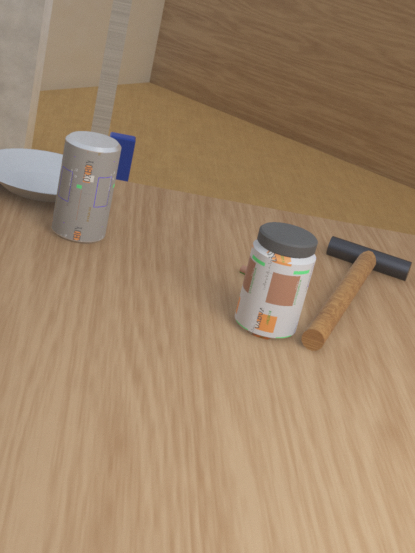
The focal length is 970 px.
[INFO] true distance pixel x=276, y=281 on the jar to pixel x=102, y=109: 159.4 cm
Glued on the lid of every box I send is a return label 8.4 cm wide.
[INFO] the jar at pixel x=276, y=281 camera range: 100.2 cm
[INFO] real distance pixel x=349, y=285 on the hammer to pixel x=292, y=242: 18.6 cm
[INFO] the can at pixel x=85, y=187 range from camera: 112.8 cm
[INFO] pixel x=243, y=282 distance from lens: 103.6 cm
